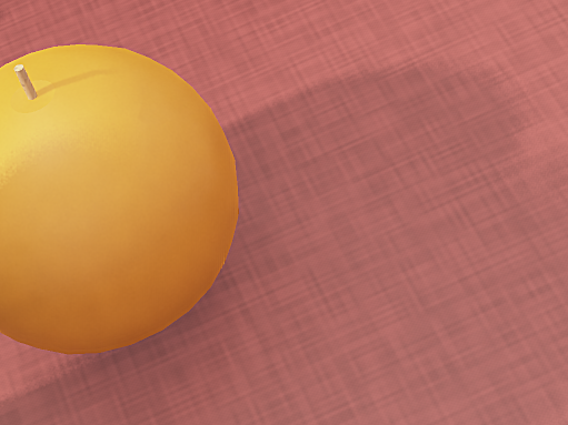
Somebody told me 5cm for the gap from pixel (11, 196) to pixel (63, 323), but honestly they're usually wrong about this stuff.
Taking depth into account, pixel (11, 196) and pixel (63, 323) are 3.6cm apart.
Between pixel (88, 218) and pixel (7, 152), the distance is 2.7cm.
